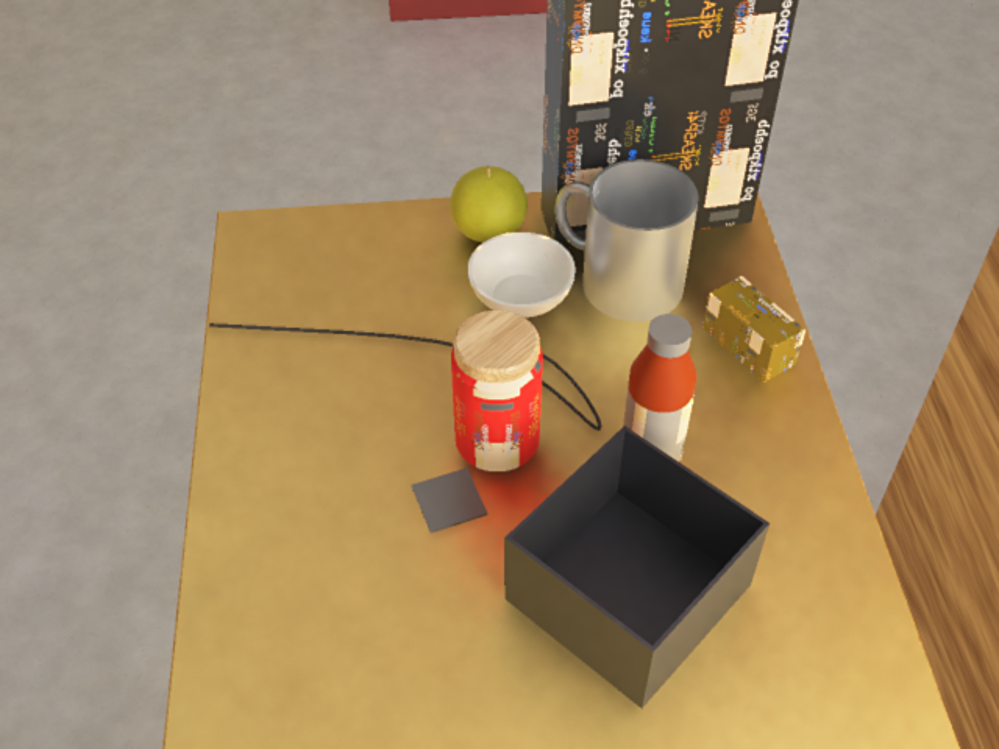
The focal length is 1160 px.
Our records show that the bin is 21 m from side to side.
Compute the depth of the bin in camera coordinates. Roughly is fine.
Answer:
0.86 m
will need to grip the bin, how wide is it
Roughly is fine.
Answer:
Roughly 0.15 m. The 21 m figure must have the wrong number or unit.
